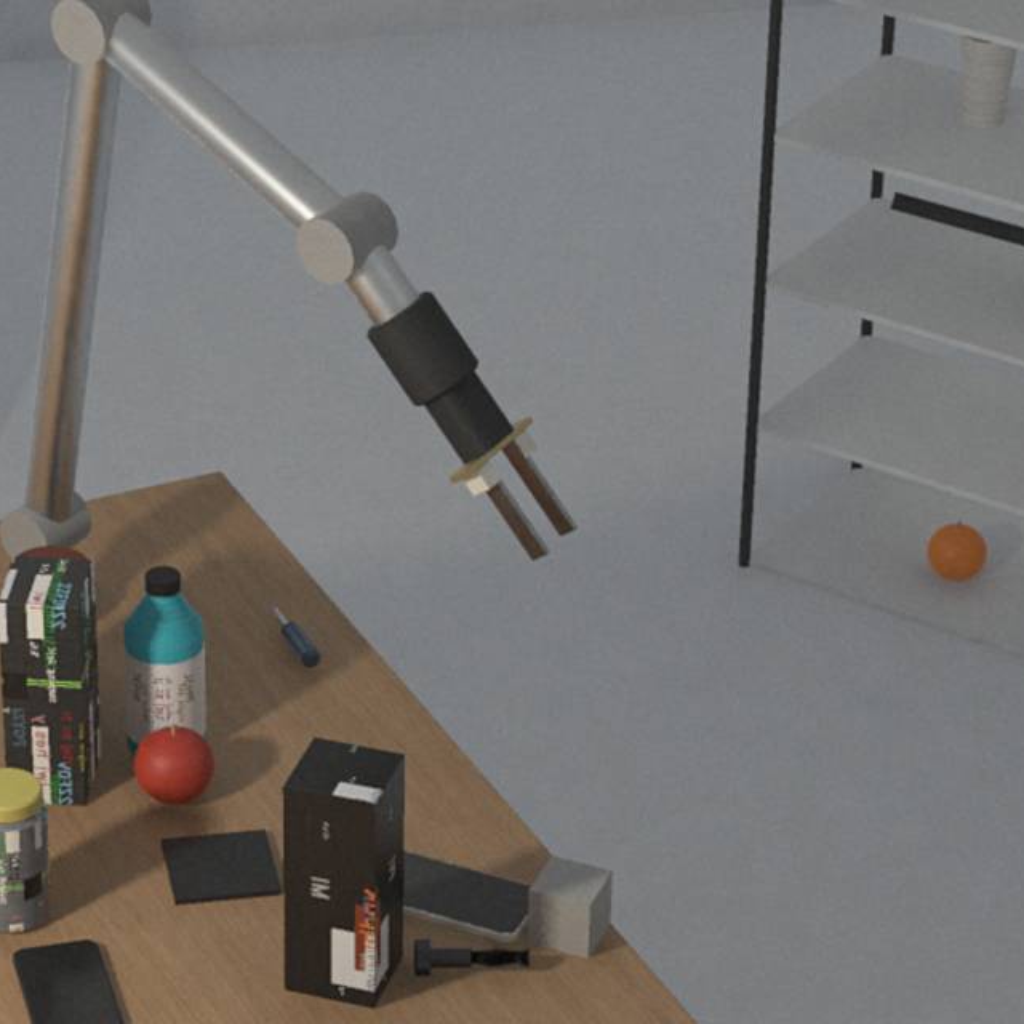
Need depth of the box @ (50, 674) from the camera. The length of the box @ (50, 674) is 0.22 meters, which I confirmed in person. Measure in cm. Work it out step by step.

True size = 22.0 cm (your figure)
Endpoints: (44, 558), (53, 804)
Size in the image = √((53 − 44)² + (804 − 558)²) = 246 px
Focal length ≈ 4090 px
Depth = focal length × true size / size in the image = 4090 × 22.0 / 246 = 365.8 cm
